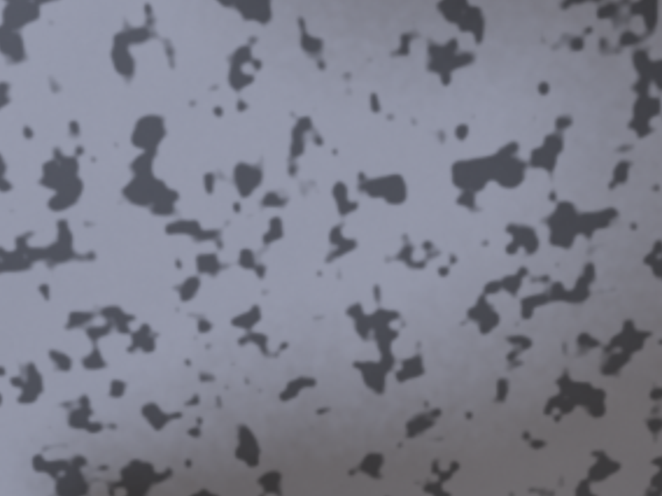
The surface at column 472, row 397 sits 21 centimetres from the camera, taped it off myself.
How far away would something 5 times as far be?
105 centimetres
